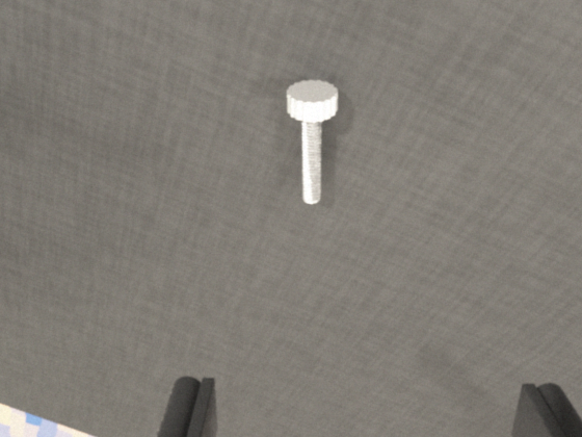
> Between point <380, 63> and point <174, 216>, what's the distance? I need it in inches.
3.8 inches
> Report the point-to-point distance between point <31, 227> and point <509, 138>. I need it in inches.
7.3 inches
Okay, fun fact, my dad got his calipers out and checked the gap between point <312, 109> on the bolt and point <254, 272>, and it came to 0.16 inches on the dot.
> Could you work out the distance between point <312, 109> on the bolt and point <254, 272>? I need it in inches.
0.16 inches can't be right. It looks like about 3.4 inches.
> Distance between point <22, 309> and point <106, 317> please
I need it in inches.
1.8 inches
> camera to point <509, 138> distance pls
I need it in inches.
6.3 inches
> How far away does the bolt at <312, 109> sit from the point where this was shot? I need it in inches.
5.9 inches
